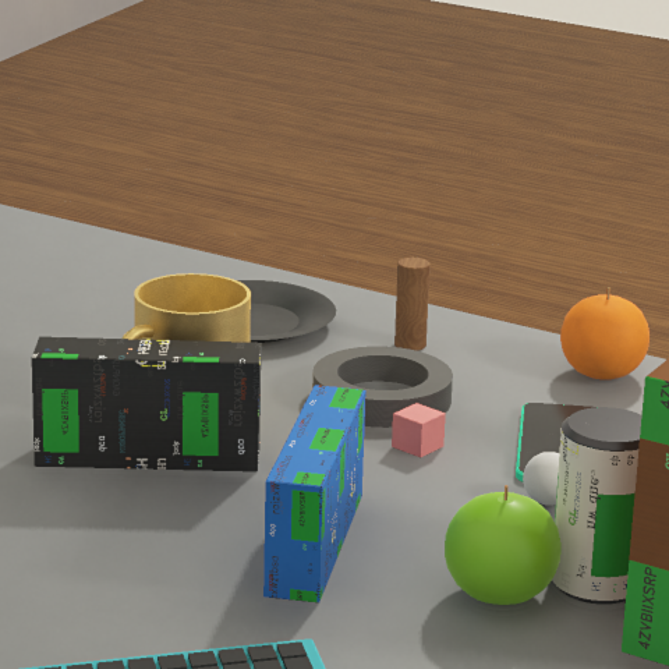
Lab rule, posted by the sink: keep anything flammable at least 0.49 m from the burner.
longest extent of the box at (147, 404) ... 0.17 m
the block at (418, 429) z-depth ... 1.66 m
